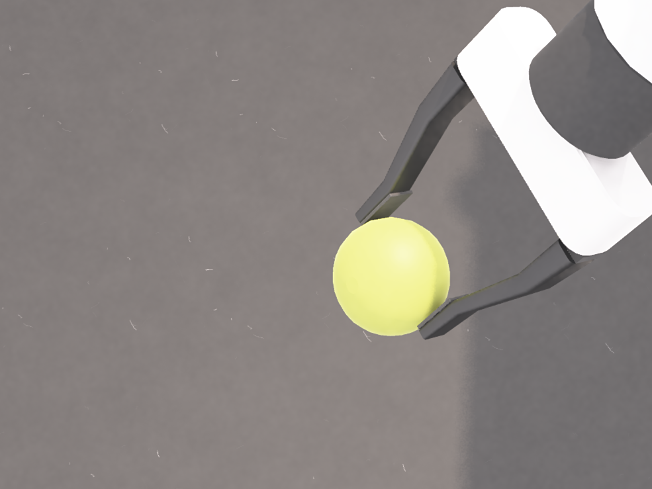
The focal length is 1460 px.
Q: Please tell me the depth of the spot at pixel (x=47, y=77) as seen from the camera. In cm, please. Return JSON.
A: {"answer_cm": 217}
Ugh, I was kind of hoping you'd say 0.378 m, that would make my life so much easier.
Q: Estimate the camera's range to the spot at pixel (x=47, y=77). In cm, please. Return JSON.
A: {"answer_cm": 217}
